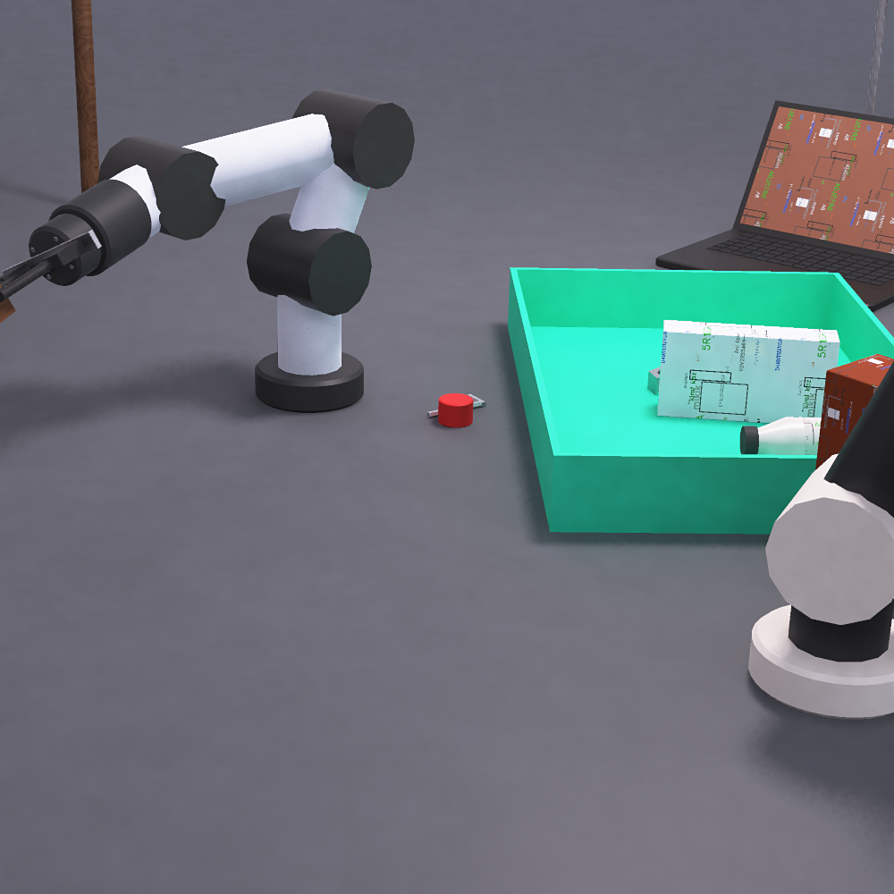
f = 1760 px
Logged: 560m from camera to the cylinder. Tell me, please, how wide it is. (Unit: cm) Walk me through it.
560m can't be right, so I'll go by the picture.
Depth: about 182.4 cm
Edge pixels: (438, 410), (472, 410)
Size in the image = 472 - 438 = 34 px
Real size = depth * size in the image / focal length = 182.4 * 34 / 1760 = 3.5 cm
